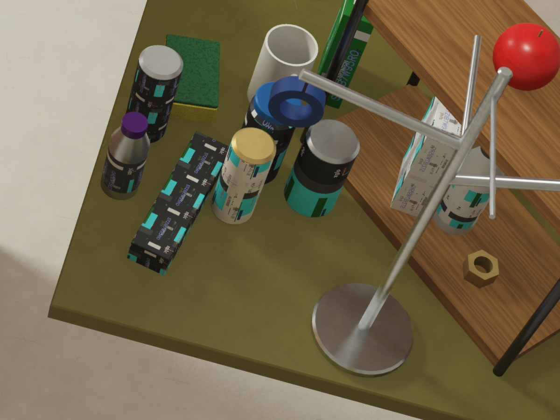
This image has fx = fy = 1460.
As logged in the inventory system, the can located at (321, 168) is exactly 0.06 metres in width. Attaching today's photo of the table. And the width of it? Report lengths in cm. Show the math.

Physical span = 6.0 cm (as stated)
No estimate is needed, so the answer is 6.0 cm.
